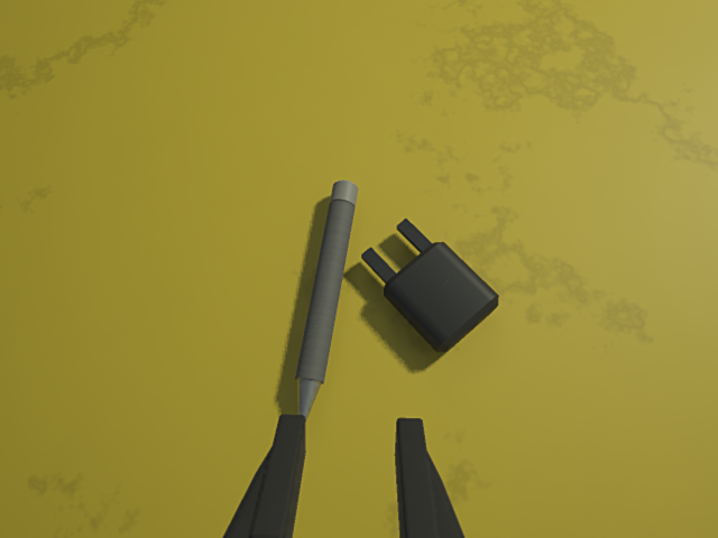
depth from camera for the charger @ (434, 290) About 25.3 cm from the camera.
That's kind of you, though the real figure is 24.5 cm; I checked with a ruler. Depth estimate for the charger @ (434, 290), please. The stated value is 24.5 cm.
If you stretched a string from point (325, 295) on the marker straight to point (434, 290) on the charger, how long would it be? I get 4.7 cm.
